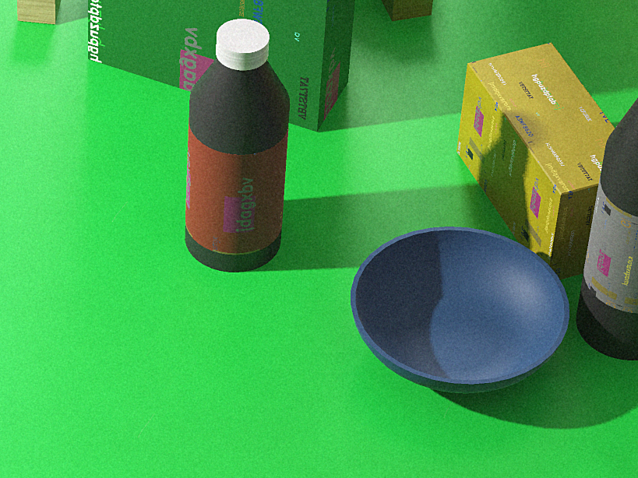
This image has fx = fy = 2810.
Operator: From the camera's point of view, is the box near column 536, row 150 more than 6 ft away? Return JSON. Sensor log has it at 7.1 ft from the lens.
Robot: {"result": true}
